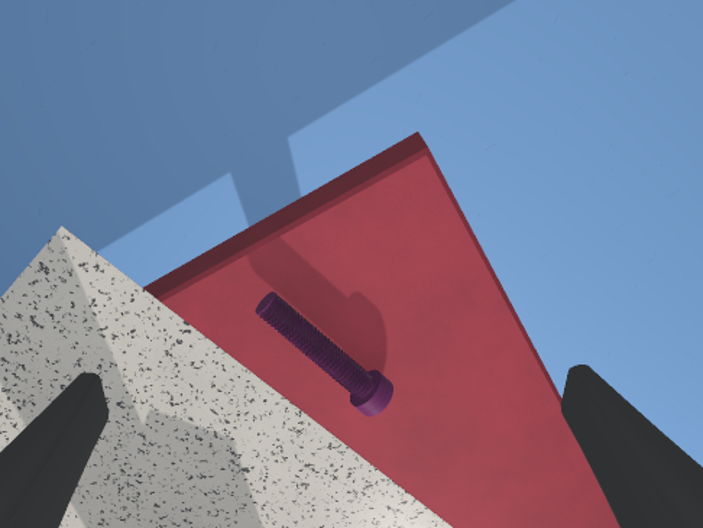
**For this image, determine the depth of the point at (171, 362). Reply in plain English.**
Estimated at 9.5 in.

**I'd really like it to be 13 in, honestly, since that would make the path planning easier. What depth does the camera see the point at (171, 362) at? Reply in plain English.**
About 9.5 in from the camera.

